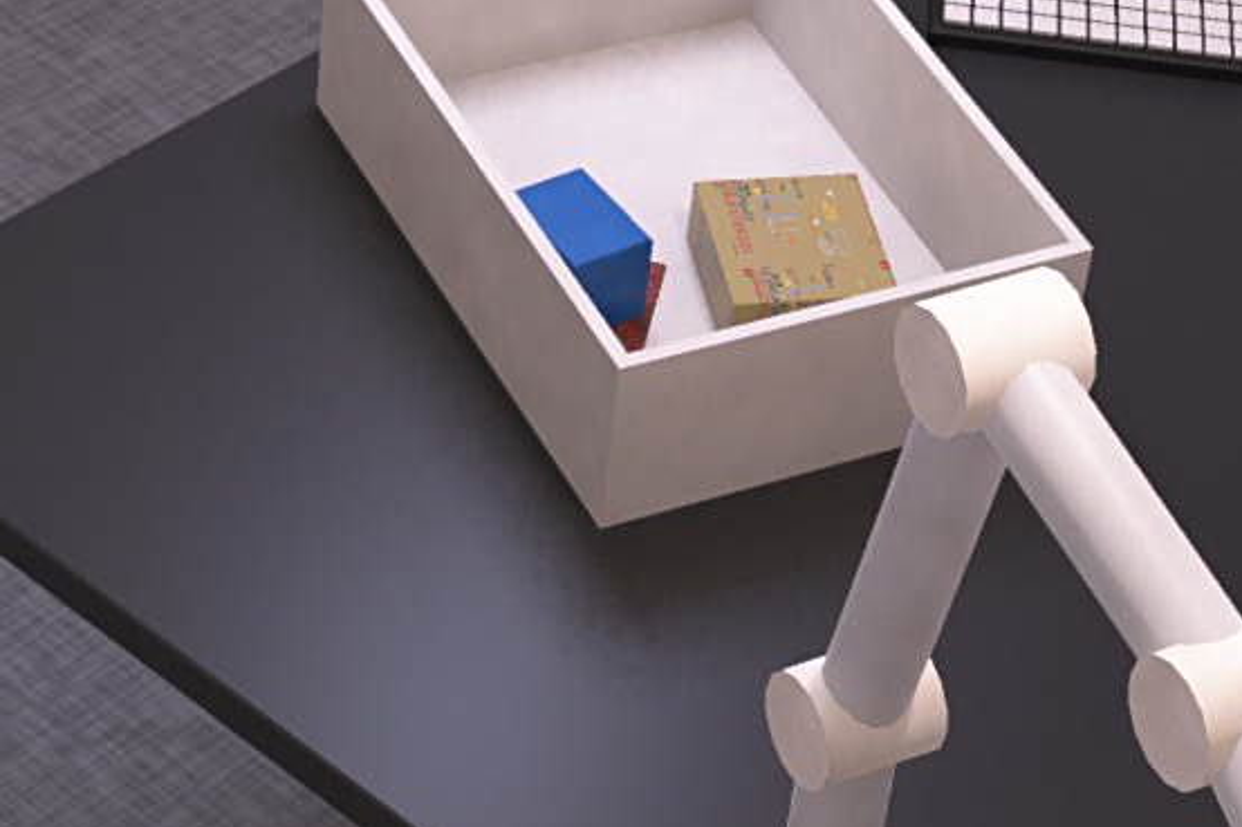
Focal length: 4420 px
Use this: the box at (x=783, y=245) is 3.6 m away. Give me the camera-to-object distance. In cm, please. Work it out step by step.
Depth ≈ 360.0 cm (given)
So the depth is 360.0 cm.
